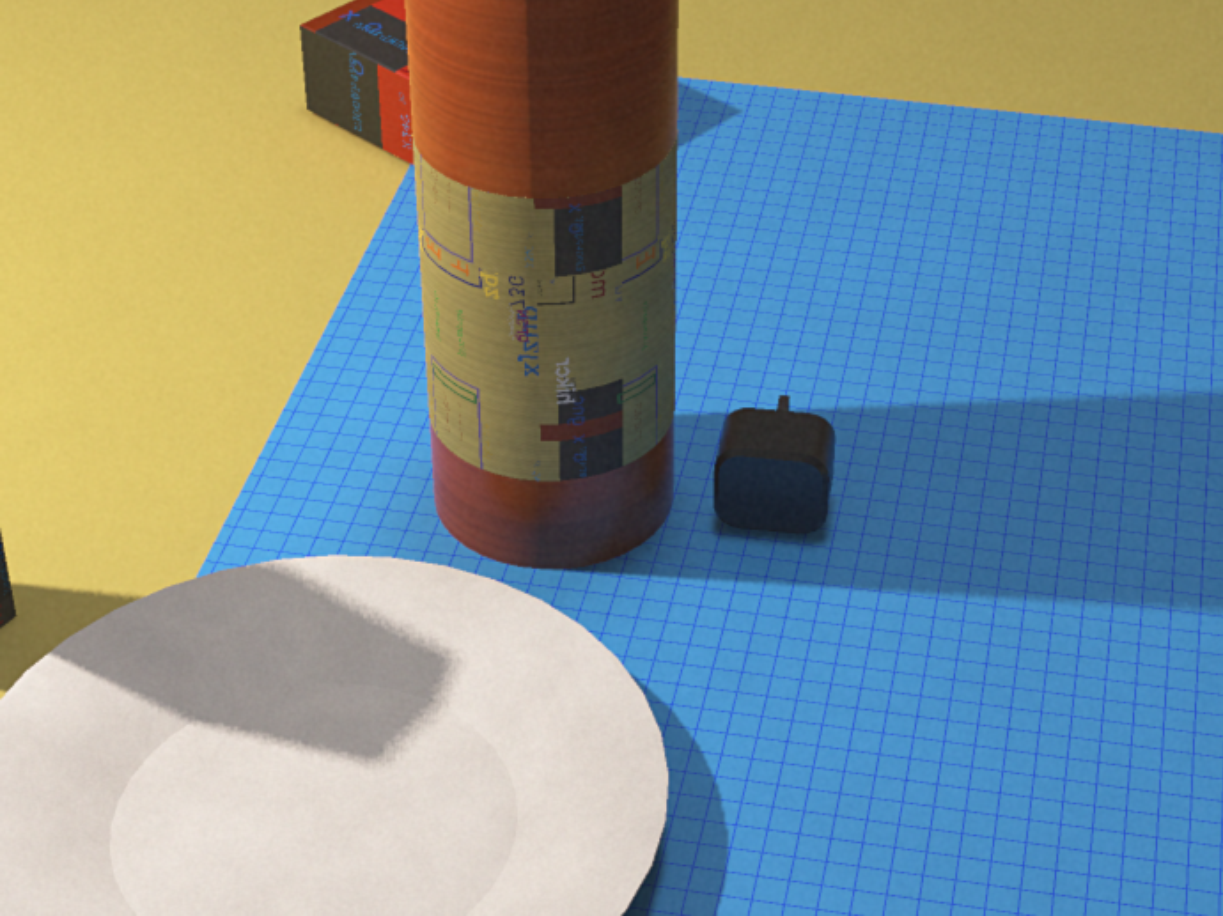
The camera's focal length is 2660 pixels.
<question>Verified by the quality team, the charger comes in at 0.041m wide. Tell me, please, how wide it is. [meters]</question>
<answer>0.041 m</answer>
